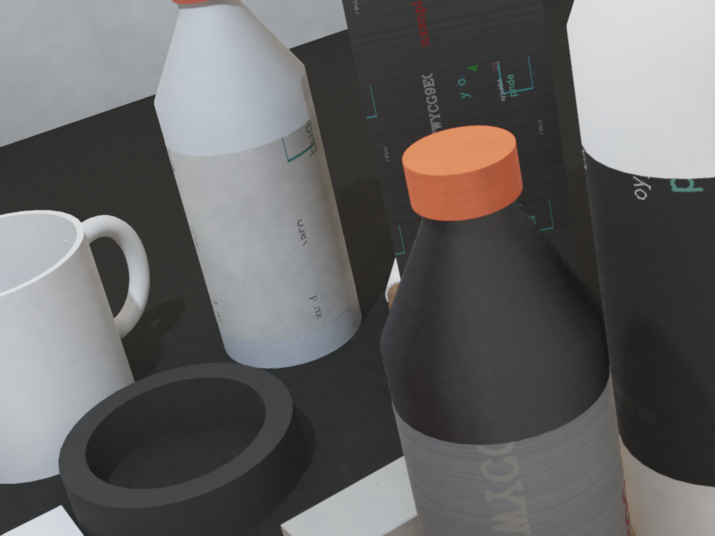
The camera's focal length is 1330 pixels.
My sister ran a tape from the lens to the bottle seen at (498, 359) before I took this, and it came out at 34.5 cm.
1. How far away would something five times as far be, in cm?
172.5 cm.
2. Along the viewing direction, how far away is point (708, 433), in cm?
Approximately 41.4 cm.
